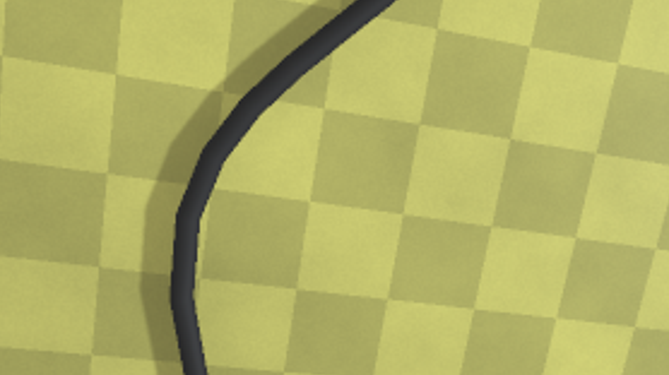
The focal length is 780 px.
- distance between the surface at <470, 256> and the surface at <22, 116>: 0.12 metres.
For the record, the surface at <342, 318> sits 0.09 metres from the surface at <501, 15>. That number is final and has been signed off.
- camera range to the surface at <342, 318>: 0.21 metres.
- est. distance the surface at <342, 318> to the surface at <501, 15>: 0.09 metres.
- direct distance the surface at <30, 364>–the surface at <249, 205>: 0.07 metres.
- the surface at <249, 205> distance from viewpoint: 0.2 metres.
